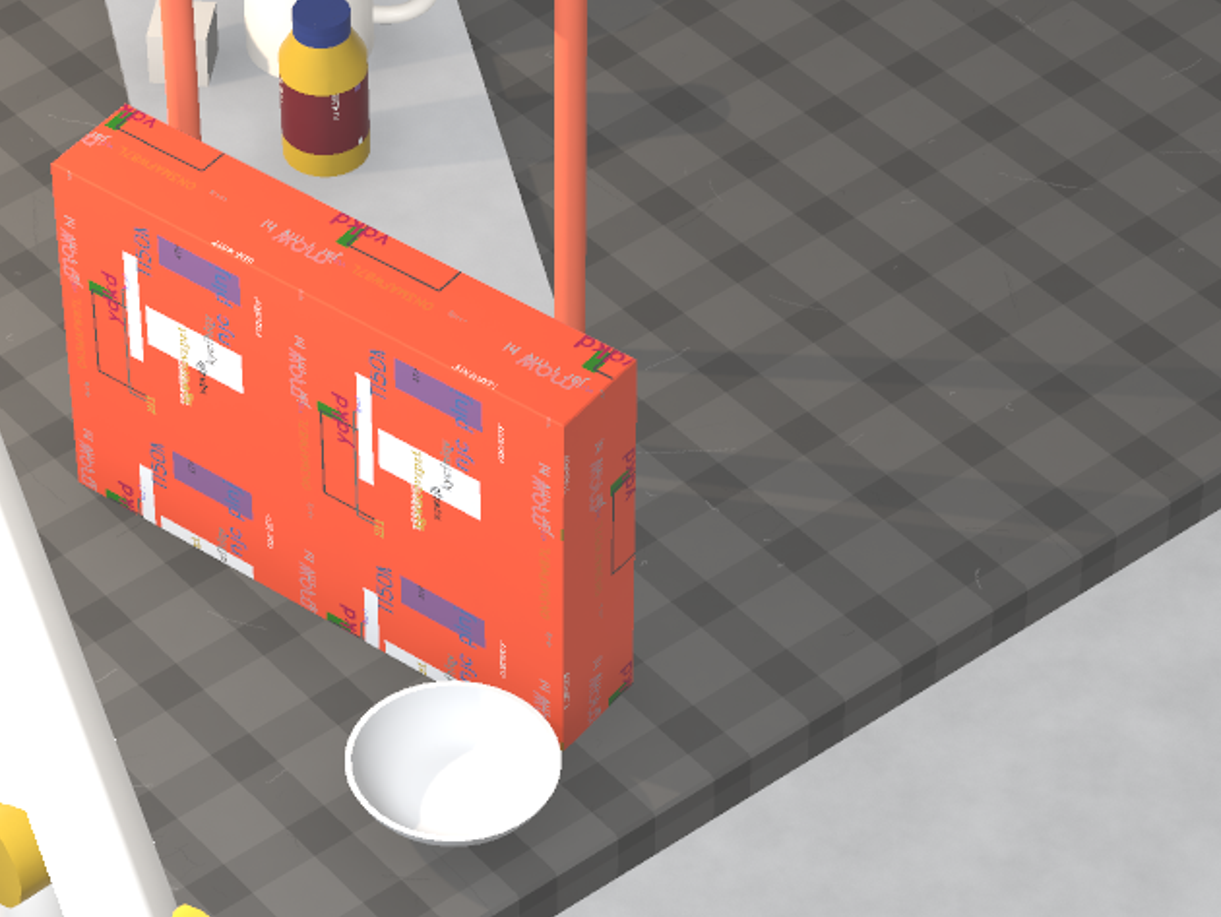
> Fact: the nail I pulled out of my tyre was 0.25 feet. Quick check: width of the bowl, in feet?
Roughly 0.3 feet
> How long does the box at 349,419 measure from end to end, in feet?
Roughly 1 foot
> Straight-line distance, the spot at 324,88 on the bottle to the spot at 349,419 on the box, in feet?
Roughly 1.1 feet
